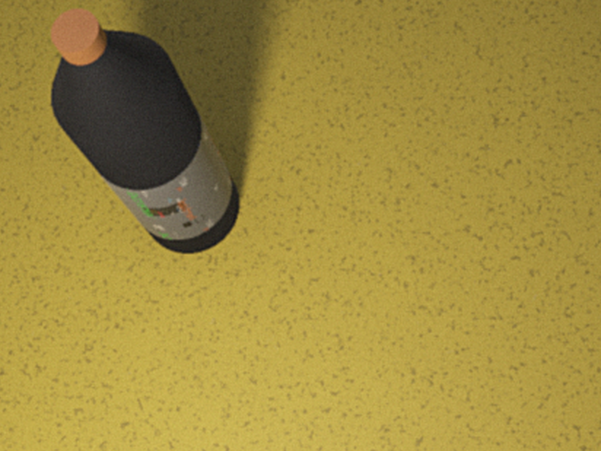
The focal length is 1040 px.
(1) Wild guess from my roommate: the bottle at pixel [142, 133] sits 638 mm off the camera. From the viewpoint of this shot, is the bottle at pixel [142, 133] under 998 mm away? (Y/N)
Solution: Y
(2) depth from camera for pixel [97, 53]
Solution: Maybe 641 mm.
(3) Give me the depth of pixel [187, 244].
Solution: The camera is 887 mm from pixel [187, 244].
